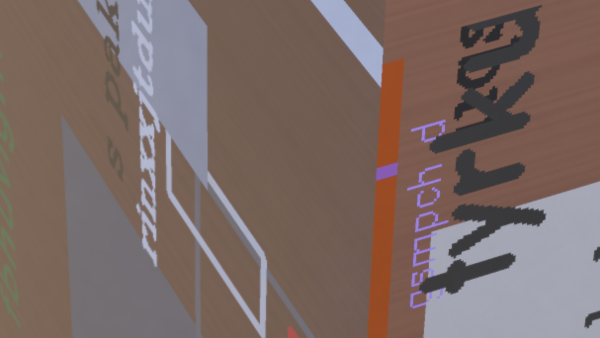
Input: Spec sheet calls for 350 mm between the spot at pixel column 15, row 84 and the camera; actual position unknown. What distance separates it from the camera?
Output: 444 mm.
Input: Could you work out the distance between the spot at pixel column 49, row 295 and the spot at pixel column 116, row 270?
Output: 48 mm.
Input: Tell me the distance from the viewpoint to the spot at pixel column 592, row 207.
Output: 322 mm.
